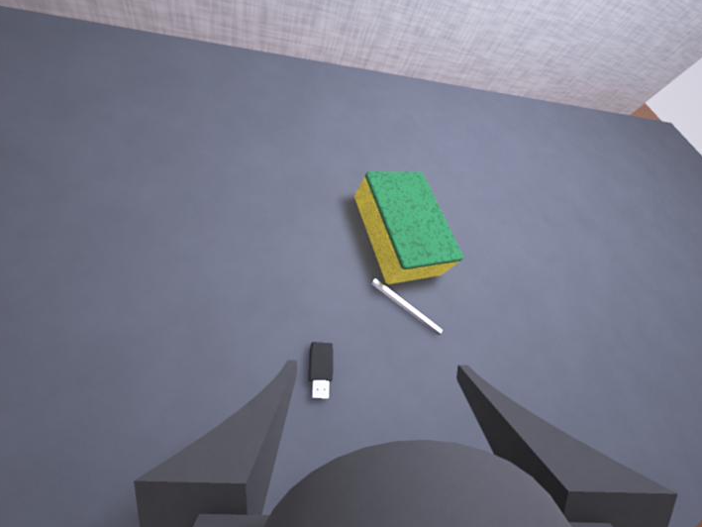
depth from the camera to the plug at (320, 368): 23 cm
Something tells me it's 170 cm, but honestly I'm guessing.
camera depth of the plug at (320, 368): 23 cm
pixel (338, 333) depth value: 26 cm
